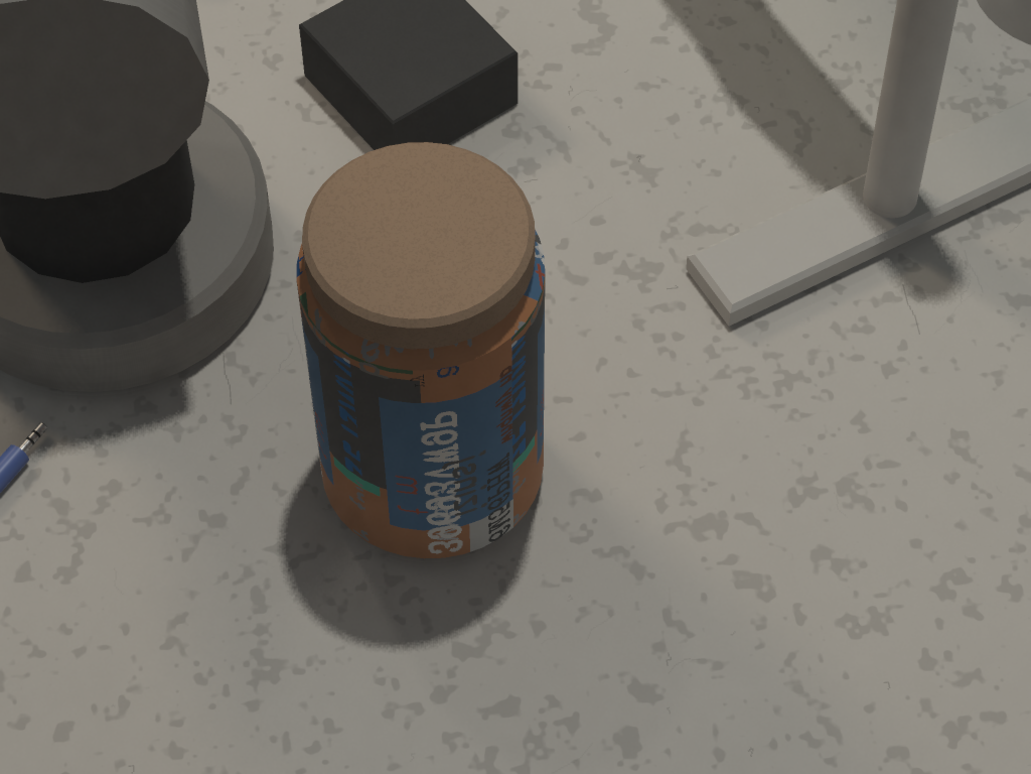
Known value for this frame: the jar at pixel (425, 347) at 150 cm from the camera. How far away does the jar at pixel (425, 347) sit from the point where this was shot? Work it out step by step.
Depth ≈ 150.0 cm (given)
So the depth is 150.0 cm.
